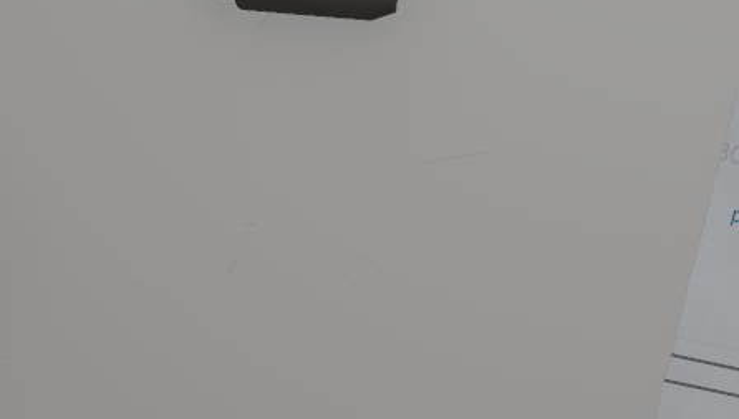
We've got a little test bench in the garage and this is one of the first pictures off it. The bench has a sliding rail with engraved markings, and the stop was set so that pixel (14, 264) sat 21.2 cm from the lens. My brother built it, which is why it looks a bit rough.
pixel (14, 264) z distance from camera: 21.2 cm
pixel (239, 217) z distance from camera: 20.6 cm
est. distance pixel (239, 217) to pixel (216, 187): 0.8 cm
